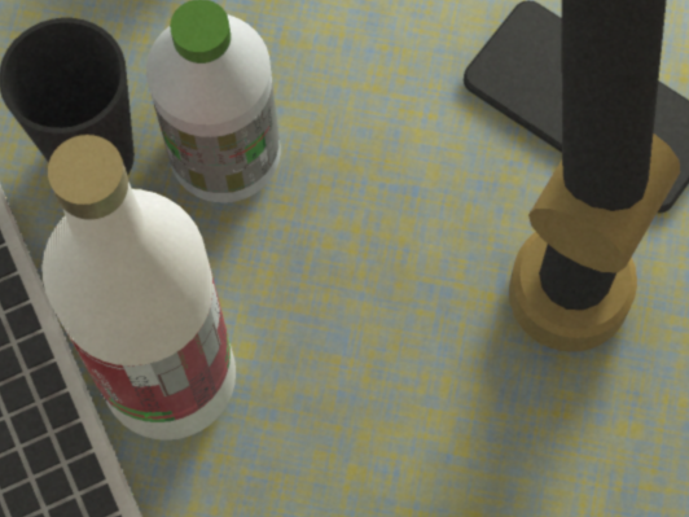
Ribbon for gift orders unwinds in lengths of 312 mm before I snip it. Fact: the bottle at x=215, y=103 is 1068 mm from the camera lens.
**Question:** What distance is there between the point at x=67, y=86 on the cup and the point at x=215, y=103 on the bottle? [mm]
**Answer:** Straight line: 153 mm.

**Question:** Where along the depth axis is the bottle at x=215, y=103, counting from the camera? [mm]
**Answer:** 1068 mm.

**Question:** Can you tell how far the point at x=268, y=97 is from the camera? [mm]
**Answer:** 1104 mm from the camera.

